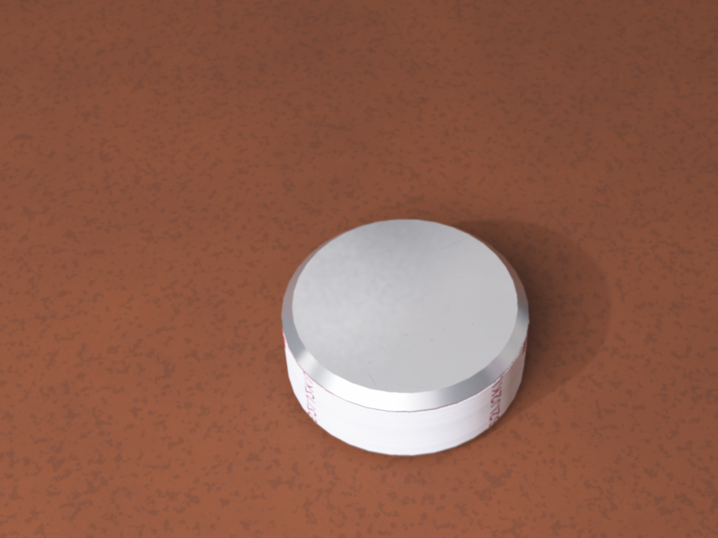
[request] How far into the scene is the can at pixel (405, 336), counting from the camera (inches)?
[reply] 15.8 in
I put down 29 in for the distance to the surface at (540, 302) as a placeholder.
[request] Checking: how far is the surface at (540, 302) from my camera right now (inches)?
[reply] 17.8 in
